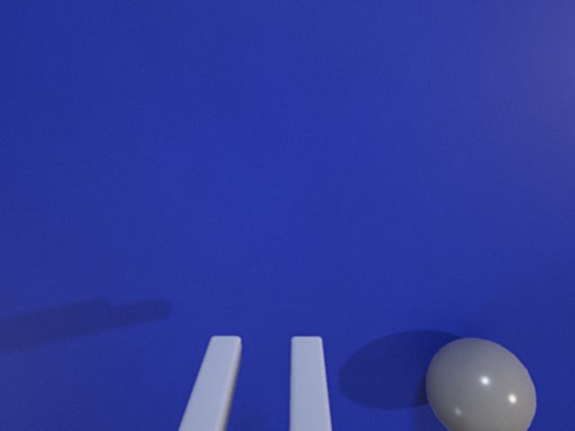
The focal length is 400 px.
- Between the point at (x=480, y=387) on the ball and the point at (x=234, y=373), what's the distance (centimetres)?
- Close to 9.9 cm.
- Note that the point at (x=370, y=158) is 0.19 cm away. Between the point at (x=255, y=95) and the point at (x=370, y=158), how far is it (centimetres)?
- roughly 5.5 cm
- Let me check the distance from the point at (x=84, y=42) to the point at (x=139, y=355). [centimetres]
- Estimated: 14.5 cm.
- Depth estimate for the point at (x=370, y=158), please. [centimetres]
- I think there's been a mix-up: it looks like 17 cm, not 0.19 cm.
